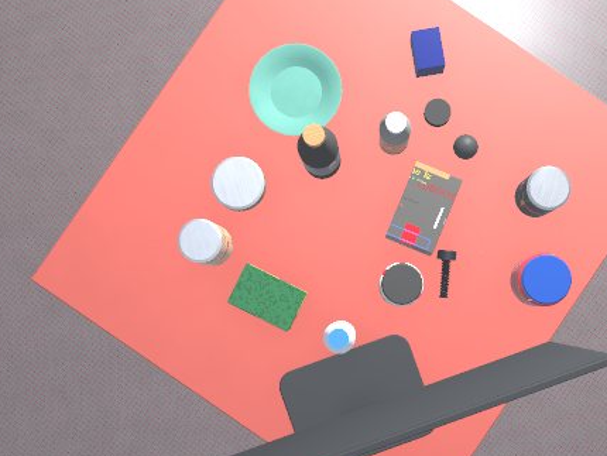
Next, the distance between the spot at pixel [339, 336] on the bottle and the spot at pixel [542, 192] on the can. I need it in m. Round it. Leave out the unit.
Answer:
0.4
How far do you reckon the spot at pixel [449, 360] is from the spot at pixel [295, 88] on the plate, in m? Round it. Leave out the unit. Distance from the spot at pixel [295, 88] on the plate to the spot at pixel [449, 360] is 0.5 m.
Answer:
0.5
